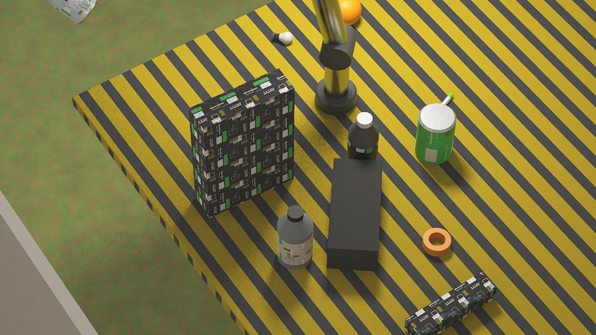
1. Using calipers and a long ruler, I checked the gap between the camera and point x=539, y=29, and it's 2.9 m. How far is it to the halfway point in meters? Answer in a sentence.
That would be 1.45 m.
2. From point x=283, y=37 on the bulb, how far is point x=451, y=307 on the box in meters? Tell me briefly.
Straight line: 0.66 m.
